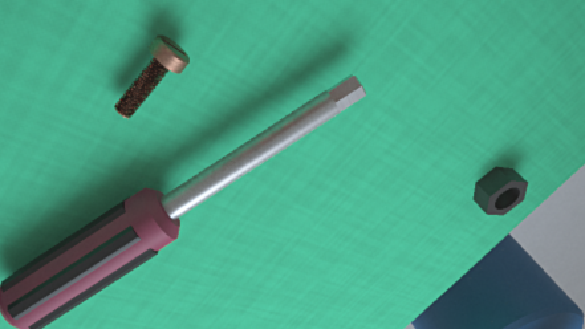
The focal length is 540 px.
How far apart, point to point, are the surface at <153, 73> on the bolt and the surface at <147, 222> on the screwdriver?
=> roughly 1.9 in
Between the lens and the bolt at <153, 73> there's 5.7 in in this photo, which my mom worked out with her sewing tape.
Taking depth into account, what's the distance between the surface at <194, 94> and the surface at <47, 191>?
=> 2.2 in
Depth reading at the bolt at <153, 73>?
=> It's 5.7 in away.
